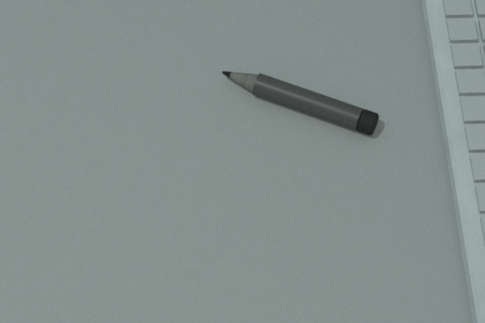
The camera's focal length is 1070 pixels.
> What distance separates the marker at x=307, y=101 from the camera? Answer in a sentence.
I'd say 59.6cm.
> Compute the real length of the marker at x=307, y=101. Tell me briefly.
9.4cm, roughly.
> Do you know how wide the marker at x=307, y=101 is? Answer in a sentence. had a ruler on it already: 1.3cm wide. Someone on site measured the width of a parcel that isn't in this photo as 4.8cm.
That's given as 1.3cm.
